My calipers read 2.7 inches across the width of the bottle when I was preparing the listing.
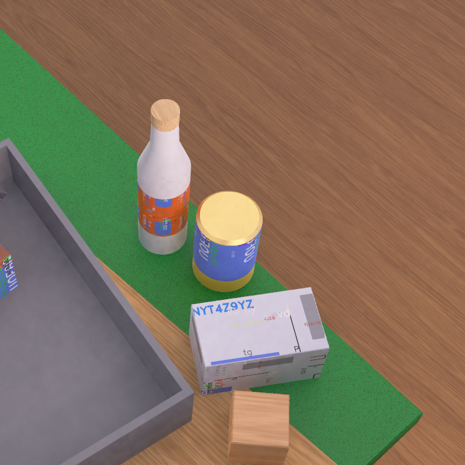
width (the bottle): 2.7 inches
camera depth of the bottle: 47.1 inches
